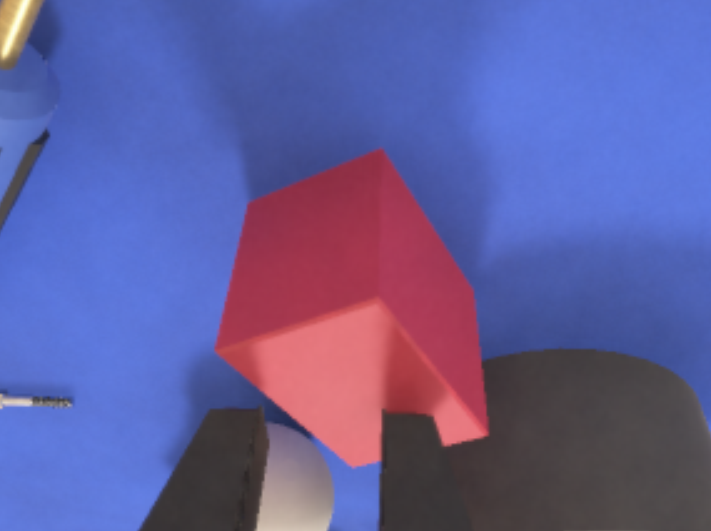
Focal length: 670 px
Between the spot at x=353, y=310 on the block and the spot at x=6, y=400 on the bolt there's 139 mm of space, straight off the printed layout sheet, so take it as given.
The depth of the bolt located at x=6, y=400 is 197 mm.
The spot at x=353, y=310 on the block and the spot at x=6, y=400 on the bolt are 139 mm apart.
